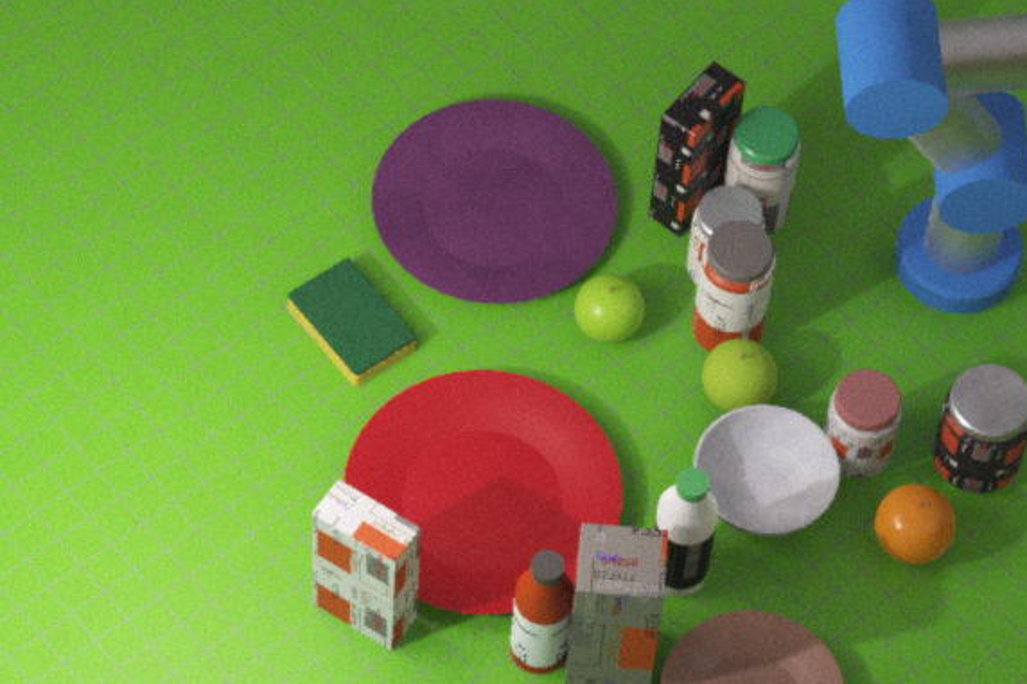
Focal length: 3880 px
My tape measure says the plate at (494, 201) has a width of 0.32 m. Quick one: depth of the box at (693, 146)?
4.97 m.
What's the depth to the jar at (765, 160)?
5.01 m.
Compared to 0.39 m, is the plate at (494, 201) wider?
No.
